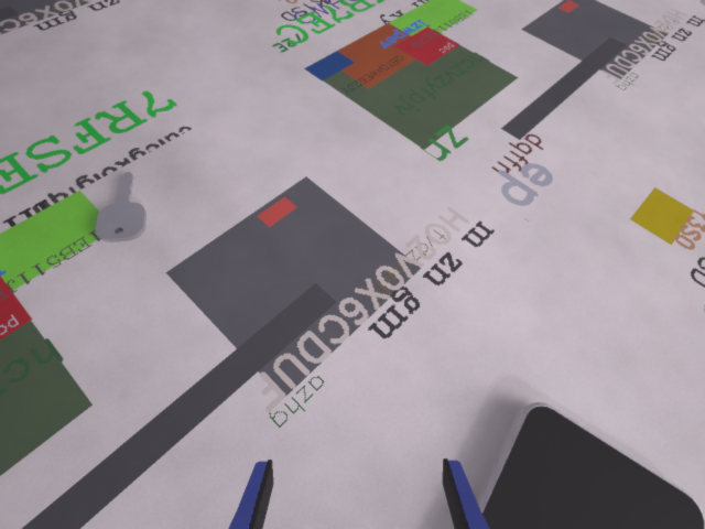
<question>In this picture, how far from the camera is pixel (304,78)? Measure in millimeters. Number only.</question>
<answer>297</answer>
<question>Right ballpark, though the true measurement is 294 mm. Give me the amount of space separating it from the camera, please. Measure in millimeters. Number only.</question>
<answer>294</answer>
